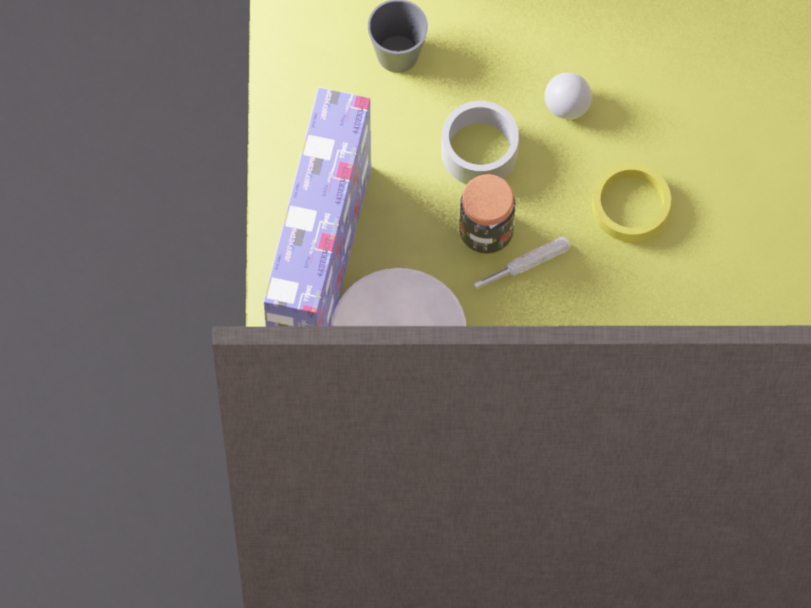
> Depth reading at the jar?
approx. 4.53 m
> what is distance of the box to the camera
approx. 4.42 m
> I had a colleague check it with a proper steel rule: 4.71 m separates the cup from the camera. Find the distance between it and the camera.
4.71 m
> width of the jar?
approx. 0.06 m
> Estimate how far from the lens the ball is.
approx. 4.63 m
